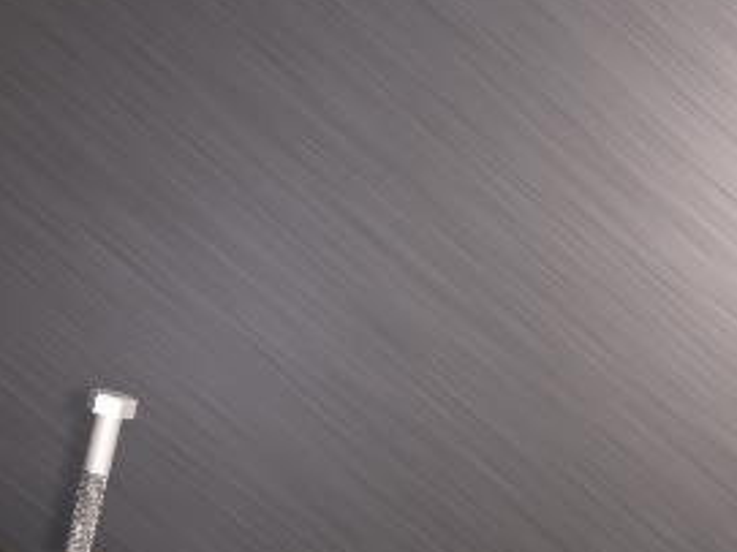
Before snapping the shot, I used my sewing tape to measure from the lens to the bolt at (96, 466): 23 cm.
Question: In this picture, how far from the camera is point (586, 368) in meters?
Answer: 0.248 metres.

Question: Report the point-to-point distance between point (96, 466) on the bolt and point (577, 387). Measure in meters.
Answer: 0.122 metres.

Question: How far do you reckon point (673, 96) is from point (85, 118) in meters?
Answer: 0.142 metres.

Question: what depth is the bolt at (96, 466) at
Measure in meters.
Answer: 0.23 metres.

